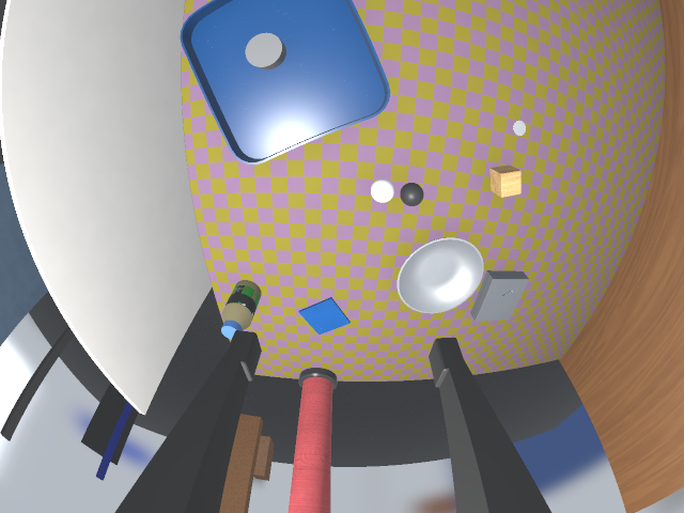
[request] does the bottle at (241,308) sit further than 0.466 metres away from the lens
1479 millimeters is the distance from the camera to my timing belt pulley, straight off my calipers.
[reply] No.
